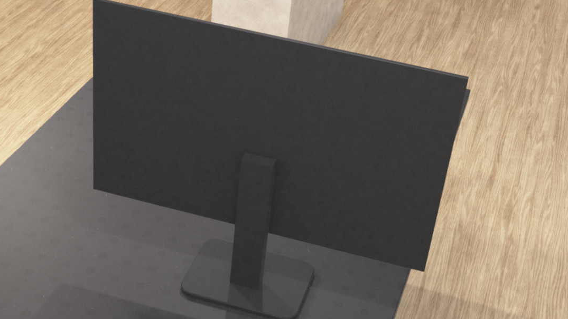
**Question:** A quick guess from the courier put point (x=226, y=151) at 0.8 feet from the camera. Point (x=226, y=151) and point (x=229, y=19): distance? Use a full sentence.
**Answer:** The distance from point (x=226, y=151) to point (x=229, y=19) is 6.1 feet.

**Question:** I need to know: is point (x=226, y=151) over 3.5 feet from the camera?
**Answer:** Yes.

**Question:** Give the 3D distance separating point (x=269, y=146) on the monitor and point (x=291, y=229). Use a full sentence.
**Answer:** Taking depth into account, point (x=269, y=146) on the monitor and point (x=291, y=229) are 0.6 feet apart.

